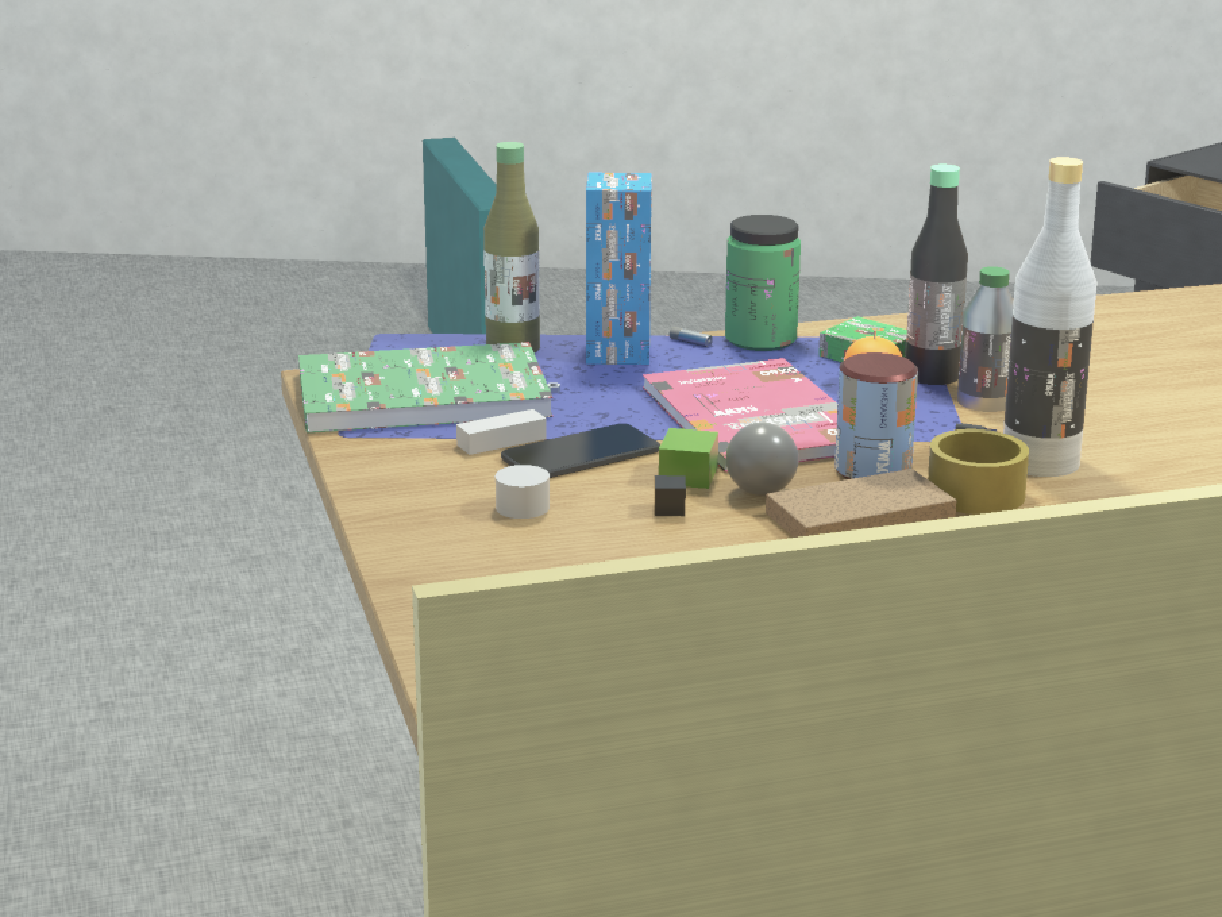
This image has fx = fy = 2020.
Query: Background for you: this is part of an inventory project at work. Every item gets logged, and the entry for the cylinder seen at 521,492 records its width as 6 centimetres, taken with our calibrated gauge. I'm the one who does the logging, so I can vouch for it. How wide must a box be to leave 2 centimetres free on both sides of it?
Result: 10 centimetres
